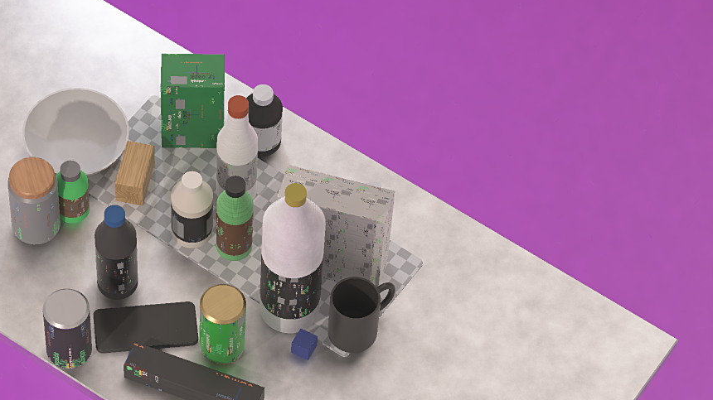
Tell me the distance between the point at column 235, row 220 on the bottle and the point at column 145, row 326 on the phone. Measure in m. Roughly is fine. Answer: 0.2 m.
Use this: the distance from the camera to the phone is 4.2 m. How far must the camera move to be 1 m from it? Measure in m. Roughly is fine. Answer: 3.2 m.
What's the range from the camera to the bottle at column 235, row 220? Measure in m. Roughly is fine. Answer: 4.2 m.
